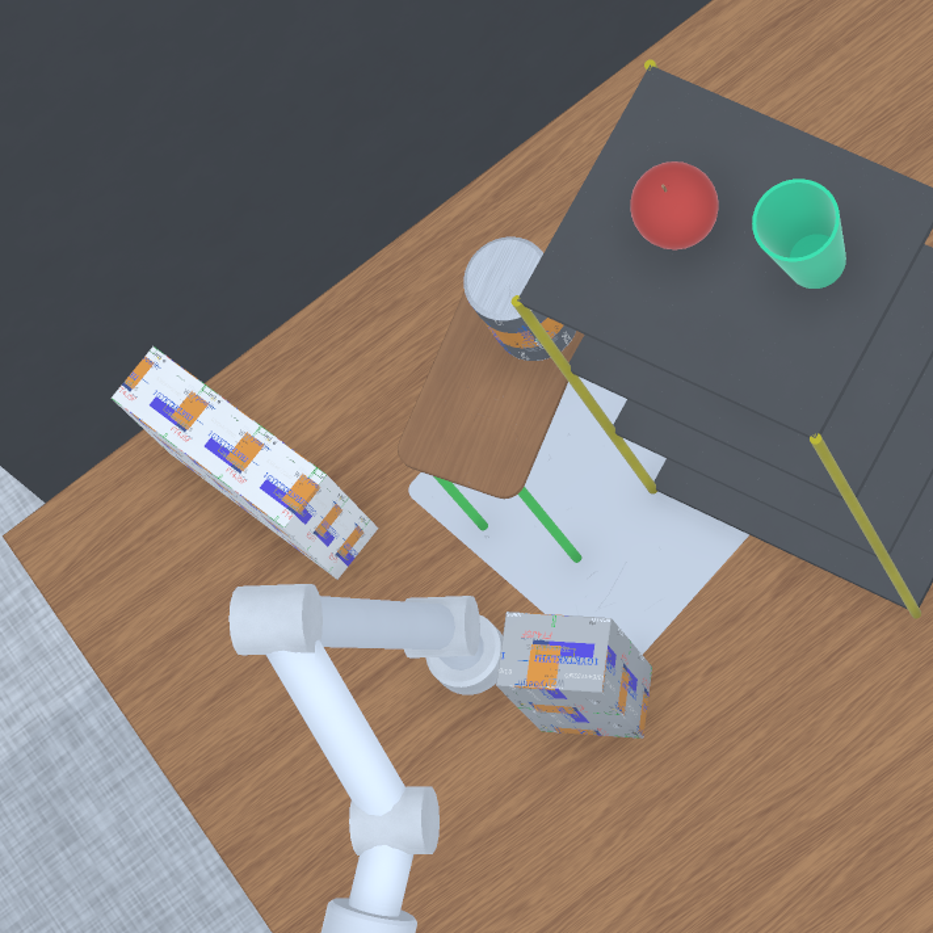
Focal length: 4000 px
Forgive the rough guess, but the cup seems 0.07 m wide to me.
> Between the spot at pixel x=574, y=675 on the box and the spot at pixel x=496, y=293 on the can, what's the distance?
As the crow flies, the spot at pixel x=574, y=675 on the box to the spot at pixel x=496, y=293 on the can is 0.34 m.
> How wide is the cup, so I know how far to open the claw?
The span of the cup from edge to edge is 0.08 m.
